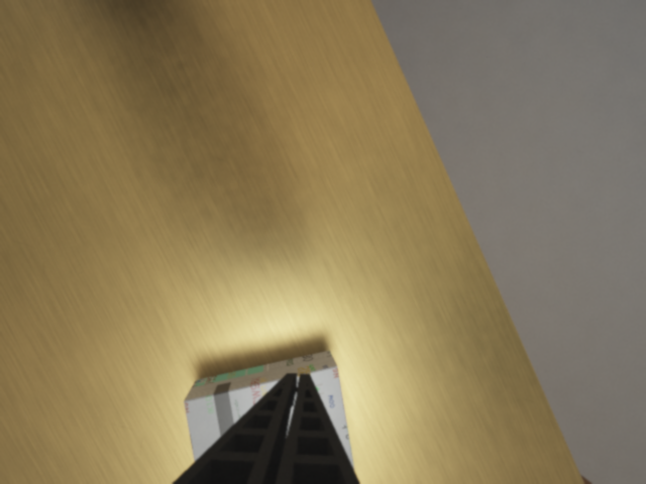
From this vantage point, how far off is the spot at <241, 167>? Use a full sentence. The z-distance from the camera to the spot at <241, 167> is 0.252 m.
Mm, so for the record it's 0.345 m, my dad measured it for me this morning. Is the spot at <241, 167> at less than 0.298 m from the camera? No
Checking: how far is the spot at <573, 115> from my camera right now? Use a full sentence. The camera sees the spot at <573, 115> at a depth of 0.601 m.
